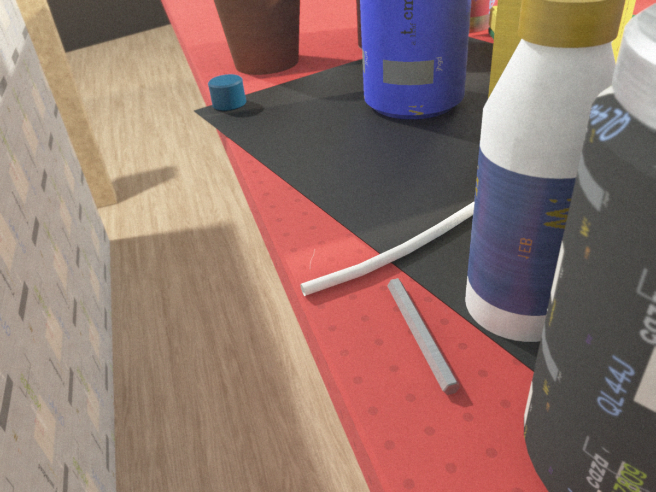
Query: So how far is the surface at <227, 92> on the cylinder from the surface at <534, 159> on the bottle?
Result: Around 31.5 cm
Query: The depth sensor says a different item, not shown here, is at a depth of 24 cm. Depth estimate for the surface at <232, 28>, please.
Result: Around 49.6 cm
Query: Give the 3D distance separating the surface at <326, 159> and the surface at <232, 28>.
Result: Around 20.2 cm
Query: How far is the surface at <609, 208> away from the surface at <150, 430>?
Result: Around 113.4 cm
